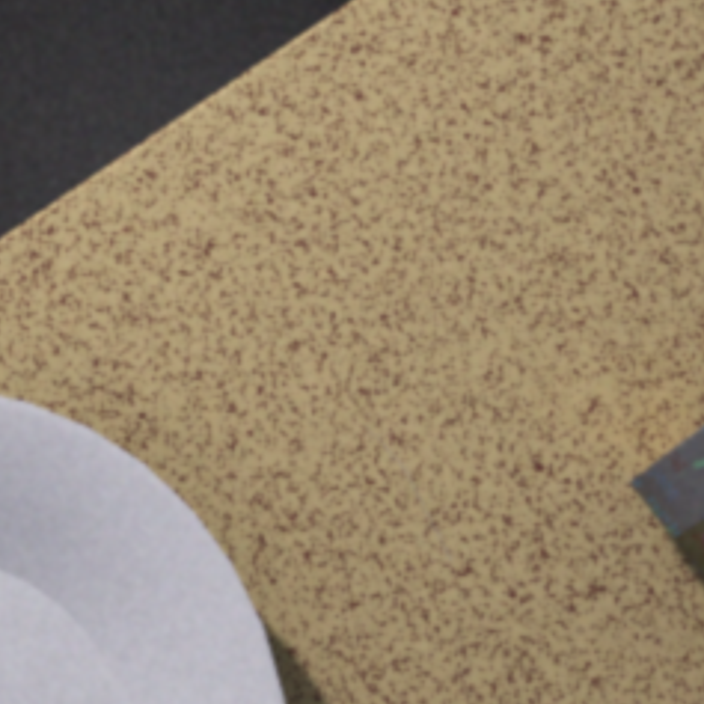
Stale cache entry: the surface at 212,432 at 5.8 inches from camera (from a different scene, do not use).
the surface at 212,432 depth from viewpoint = 12.1 inches.
